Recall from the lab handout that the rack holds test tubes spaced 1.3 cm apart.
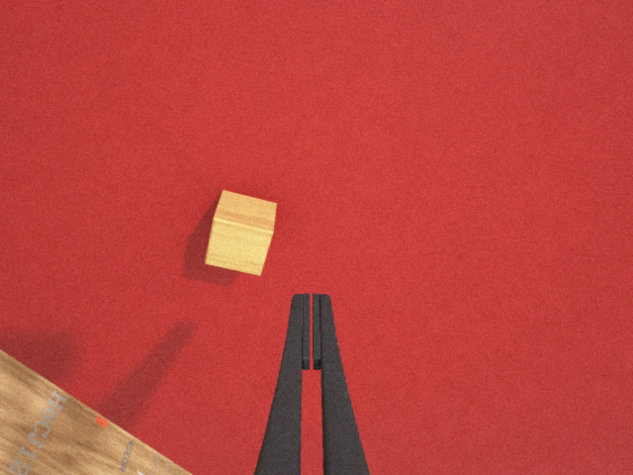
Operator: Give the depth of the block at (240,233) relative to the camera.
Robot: Approx. 19.9 cm
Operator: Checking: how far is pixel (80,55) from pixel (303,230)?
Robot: Approx. 13.1 cm
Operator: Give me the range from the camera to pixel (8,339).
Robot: Approx. 28 cm
